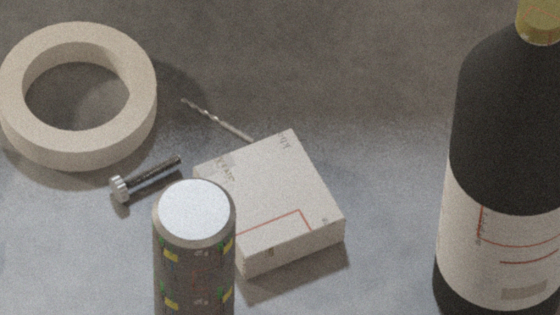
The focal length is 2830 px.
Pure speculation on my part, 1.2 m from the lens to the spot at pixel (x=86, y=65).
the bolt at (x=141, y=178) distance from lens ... 1.9 m
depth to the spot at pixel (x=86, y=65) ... 2 m
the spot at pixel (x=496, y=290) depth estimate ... 1.8 m
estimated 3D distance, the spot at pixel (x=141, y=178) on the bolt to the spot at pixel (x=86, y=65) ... 0.1 m
